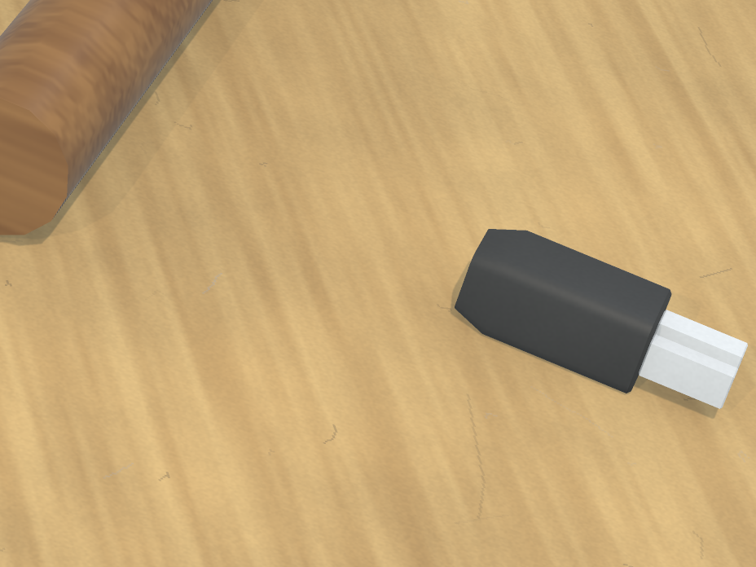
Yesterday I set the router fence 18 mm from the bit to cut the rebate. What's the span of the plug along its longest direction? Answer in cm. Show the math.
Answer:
Depth ≈ 65.2 cm
Endpoints: (468, 267), (734, 376)
Size in pixels = √((734 - 468)² + (376 - 267)²) = 287 px
Focal length ≈ 3950 px
Real size = depth × size in pixels / focal length = 65.2 × 287 / 3950 = 4.7 cm
